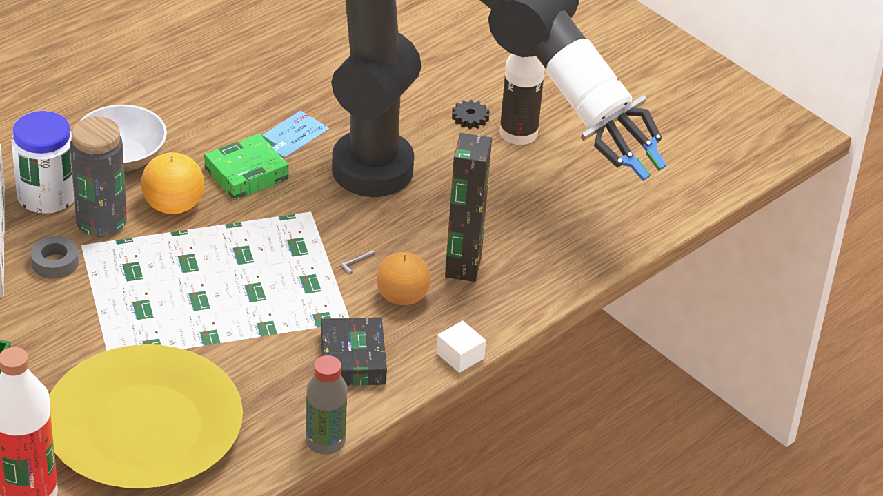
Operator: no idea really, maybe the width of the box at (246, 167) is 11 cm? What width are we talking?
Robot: 9 cm
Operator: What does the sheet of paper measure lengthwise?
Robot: 30 cm
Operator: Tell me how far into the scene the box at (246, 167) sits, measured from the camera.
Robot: 288 cm
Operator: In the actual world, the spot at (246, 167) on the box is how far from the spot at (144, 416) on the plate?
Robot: 44 cm
